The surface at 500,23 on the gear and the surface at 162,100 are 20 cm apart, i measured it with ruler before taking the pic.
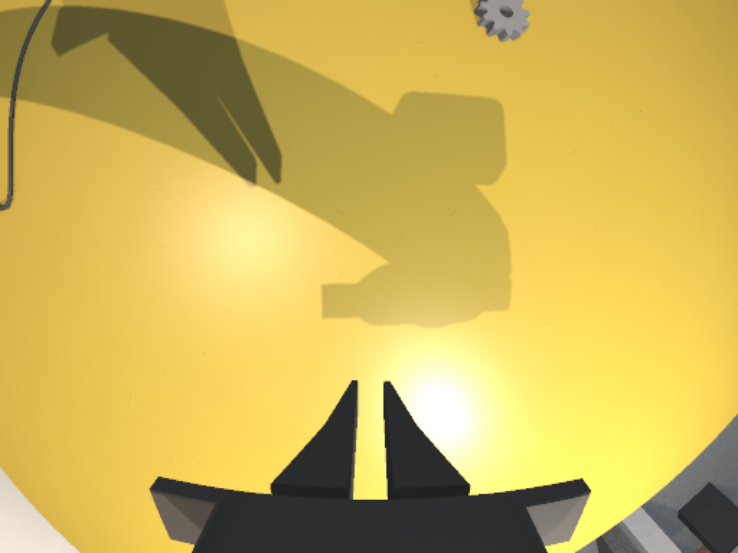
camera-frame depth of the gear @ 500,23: 17.3 cm.
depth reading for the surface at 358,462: 23.7 cm.
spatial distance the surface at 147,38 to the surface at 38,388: 26.7 cm.
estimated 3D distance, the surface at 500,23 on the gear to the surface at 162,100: 20 cm.
